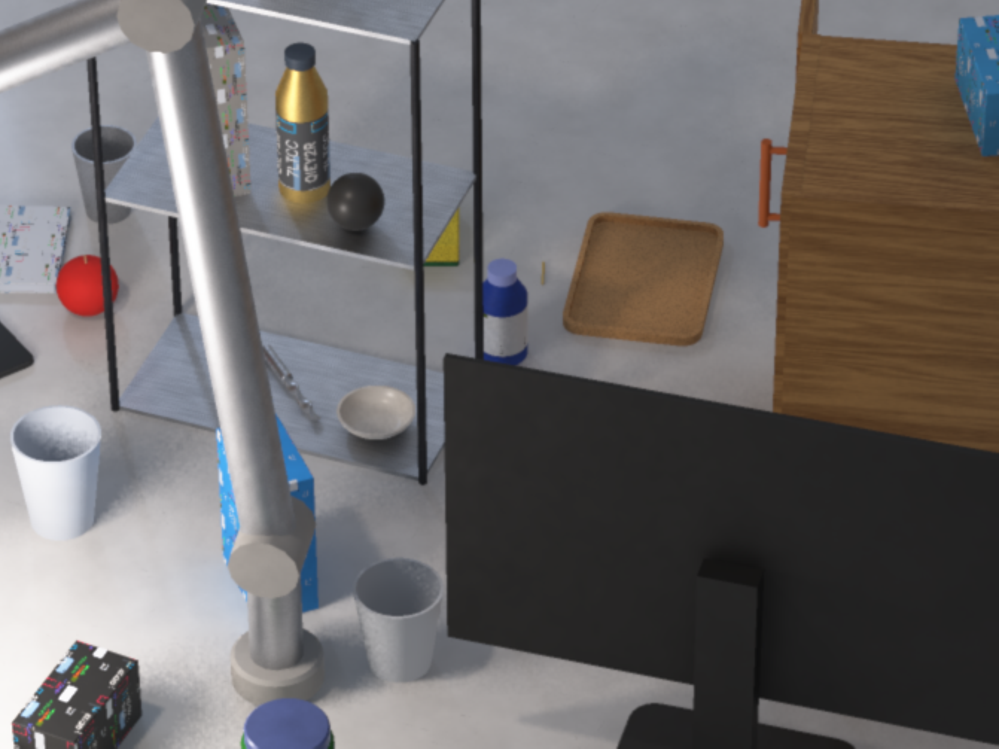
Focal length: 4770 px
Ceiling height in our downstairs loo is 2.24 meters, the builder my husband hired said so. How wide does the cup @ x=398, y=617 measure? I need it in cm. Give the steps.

Depth ≈ 448.1 cm
Endpoints: (359, 620), (438, 620)
Size in pixels = 438 - 359 = 79 px
Actual size = depth · size in pixels / focal length = 448.1 · 79 / 4770 = 7.4 cm
